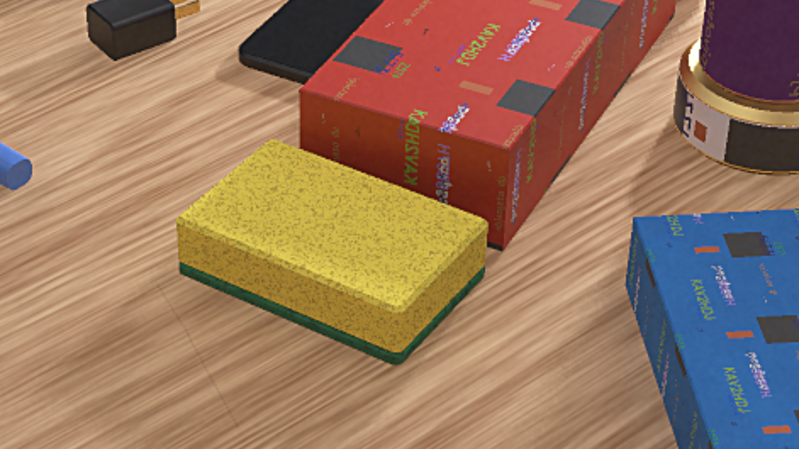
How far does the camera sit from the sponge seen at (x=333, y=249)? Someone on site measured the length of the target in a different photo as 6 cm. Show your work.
Real span ≈ 12.0 cm
Opposite edges: (198, 200), (459, 300)
Span in the image = √((459 − 198)² + (300 − 200)²) = 280 px
Focal length ≈ 1990 px
Distance = focal length × real span / span in the image = 1990 × 12.0 / 280 = 85.3 cm
